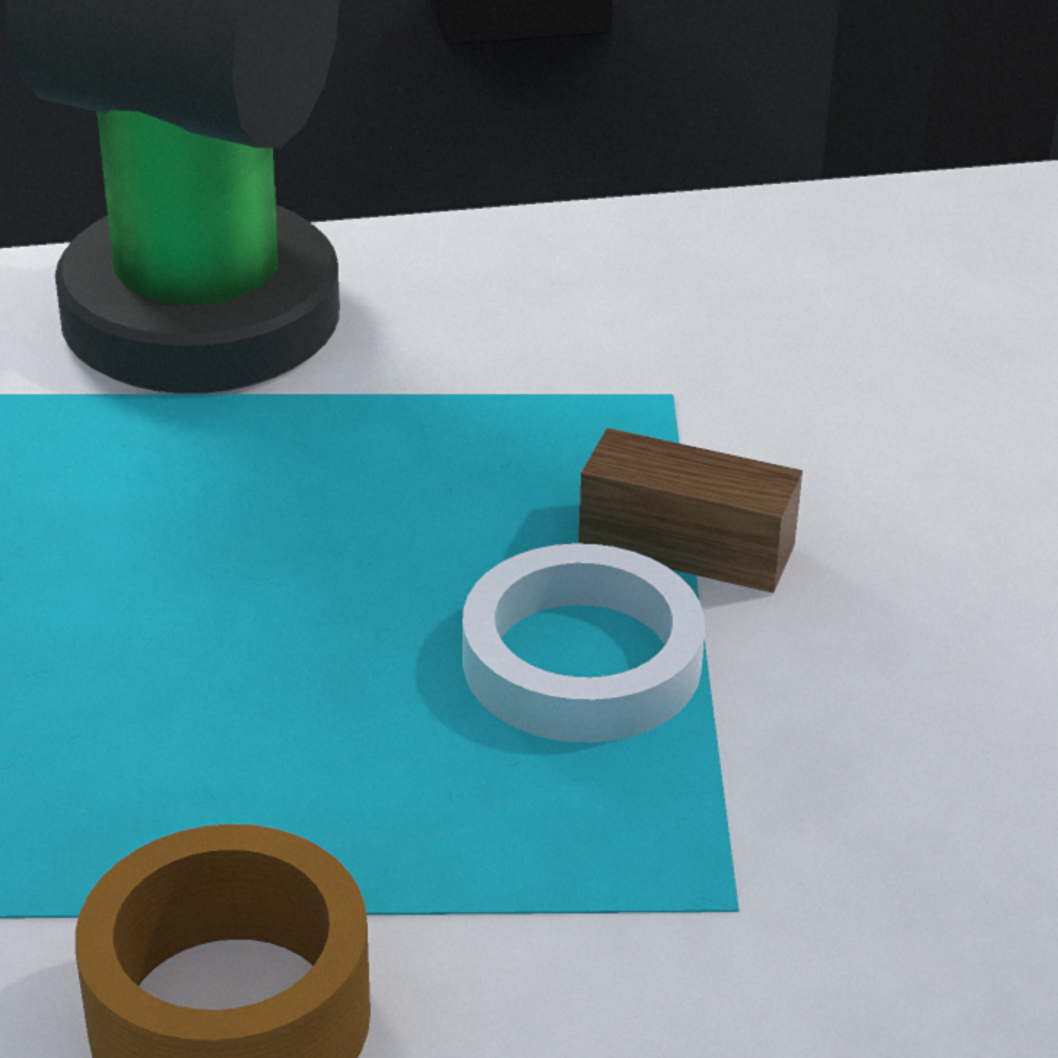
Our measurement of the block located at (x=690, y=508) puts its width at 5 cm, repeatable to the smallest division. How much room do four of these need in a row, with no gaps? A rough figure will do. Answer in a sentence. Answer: It works out to 20 cm.
